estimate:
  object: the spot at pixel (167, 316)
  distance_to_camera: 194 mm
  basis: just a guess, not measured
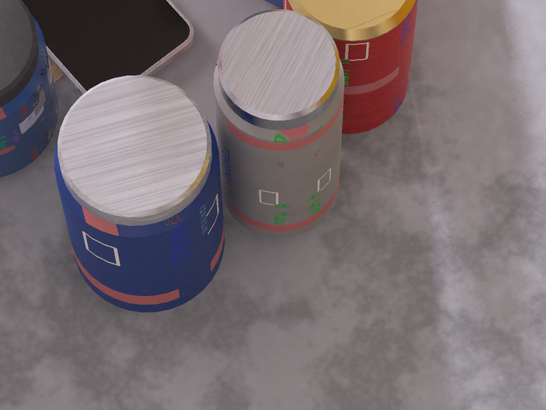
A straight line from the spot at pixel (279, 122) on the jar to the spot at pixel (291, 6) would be 81 mm long.
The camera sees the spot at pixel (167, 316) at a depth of 1225 mm.
